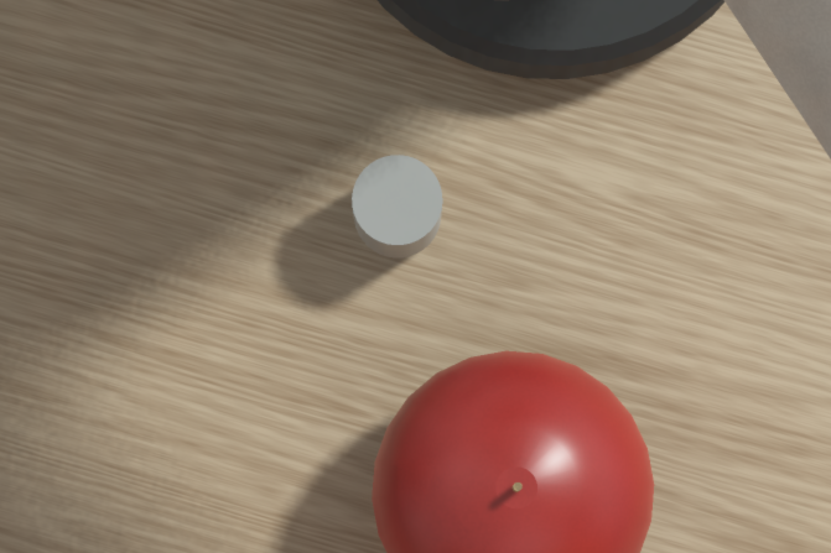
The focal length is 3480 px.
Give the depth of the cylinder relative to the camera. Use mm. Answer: 1040 mm
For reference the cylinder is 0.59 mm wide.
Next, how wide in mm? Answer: That 0.59 mm doesn't fit this picture. I'd estimate 26 mm.
